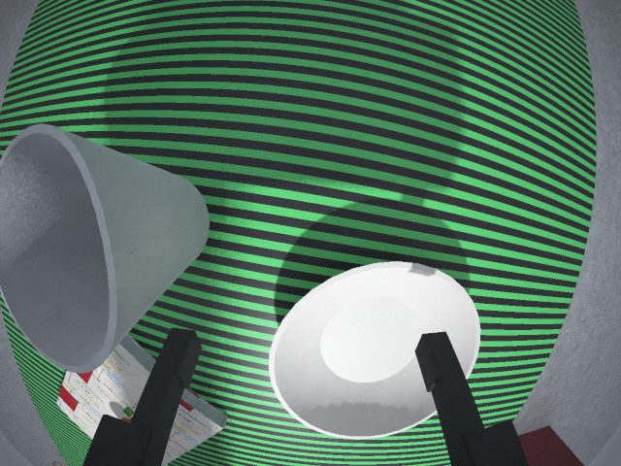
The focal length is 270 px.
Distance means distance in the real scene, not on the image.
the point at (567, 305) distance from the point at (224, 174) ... 31.3 cm.
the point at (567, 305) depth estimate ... 17.1 cm.
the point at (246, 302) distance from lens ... 17.1 cm.
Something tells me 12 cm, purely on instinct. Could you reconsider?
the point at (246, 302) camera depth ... 17.1 cm.
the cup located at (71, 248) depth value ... 10.9 cm.
